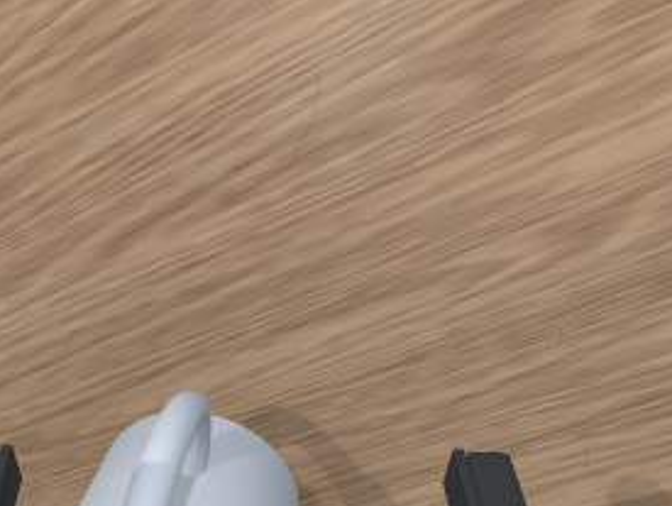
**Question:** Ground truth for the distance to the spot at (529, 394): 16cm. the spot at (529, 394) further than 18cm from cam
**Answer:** no

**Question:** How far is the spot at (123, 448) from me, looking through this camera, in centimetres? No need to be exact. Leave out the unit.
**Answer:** 16

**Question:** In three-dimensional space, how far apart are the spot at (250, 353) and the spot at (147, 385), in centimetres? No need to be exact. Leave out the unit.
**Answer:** 3

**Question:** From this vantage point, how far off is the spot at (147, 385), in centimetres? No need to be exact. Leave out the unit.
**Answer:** 17

